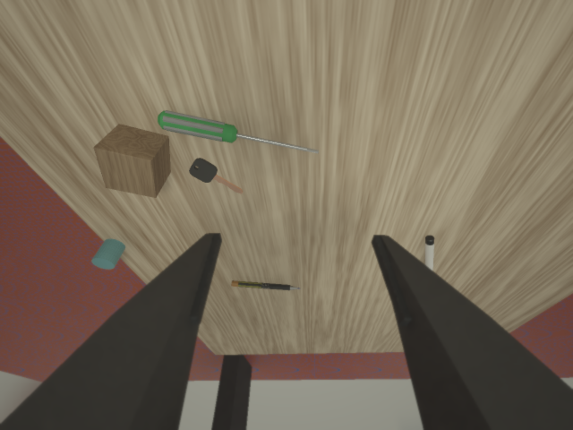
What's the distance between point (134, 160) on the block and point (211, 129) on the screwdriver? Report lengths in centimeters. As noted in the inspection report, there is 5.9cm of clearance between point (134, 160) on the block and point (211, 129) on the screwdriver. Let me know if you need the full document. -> 5.9cm.
